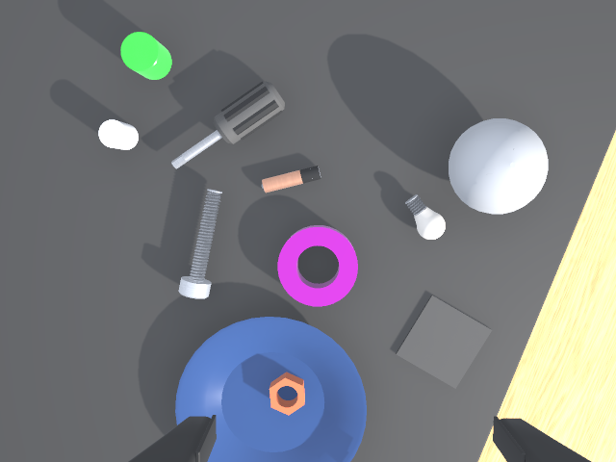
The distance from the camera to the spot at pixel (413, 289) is 423 mm.
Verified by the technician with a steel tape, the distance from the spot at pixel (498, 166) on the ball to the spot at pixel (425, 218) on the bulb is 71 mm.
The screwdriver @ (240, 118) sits 394 mm from the camera.
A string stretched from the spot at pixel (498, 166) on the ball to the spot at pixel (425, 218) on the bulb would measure 71 mm.
